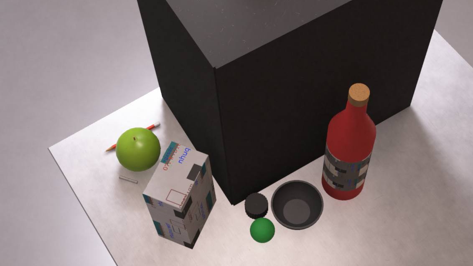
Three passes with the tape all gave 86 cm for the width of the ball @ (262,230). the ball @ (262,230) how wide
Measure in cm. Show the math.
86 cm can't be right, so I'll go by the picture.
Distance from the camera ≈ 121.8 cm
Edges: (250, 230), (274, 230)
Span in the image = 274 - 250 = 24 px
Focal length ≈ 730 px
Physical span = distance from the camera × span in the image / focal length = 121.8 × 24 / 730 = 4.0 cm
